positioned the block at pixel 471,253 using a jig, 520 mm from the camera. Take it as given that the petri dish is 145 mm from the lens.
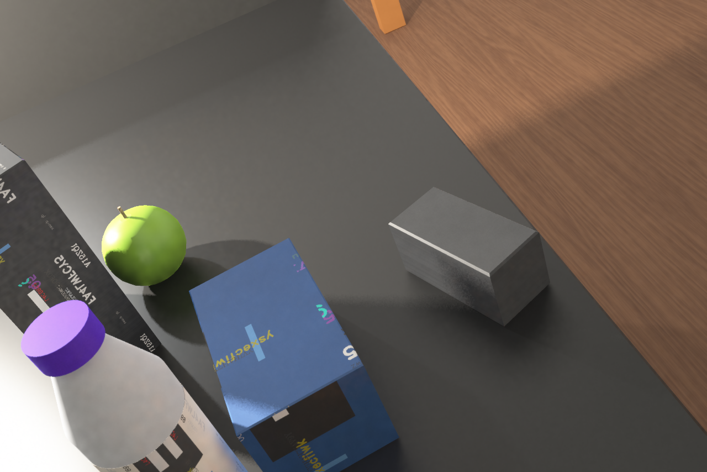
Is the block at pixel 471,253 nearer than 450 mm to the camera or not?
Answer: no
